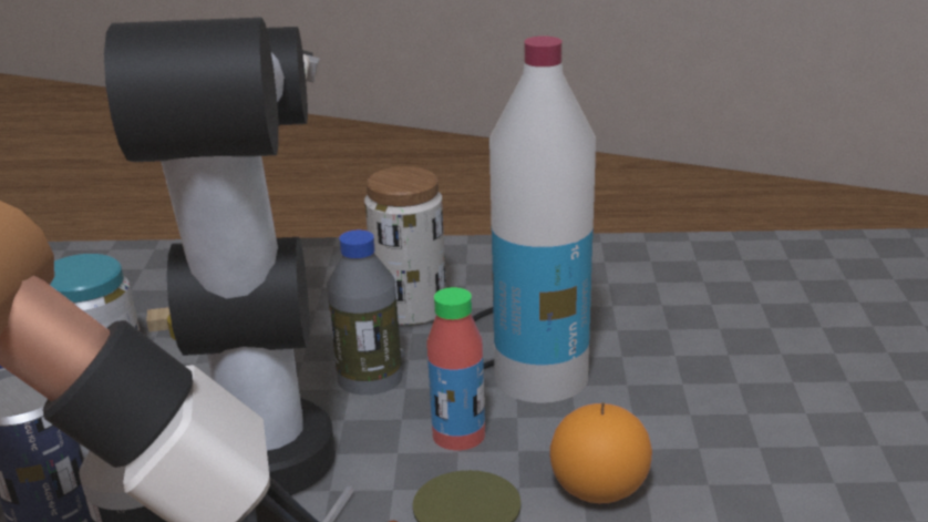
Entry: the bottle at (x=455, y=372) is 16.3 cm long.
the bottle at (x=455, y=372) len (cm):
16.3
